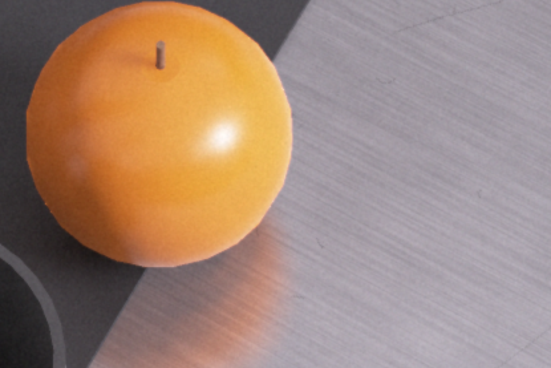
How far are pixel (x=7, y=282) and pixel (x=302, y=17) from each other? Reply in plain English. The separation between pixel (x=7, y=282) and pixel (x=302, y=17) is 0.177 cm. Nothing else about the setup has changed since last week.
I think there's been a mix-up: it looks like 0.177 m, not 0.177 cm.
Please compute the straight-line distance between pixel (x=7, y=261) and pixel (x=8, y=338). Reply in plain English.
Around 0.039 m.
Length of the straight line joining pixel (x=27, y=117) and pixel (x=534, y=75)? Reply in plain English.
Straight line: 0.156 m.
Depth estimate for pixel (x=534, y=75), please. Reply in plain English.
About 1.046 m.
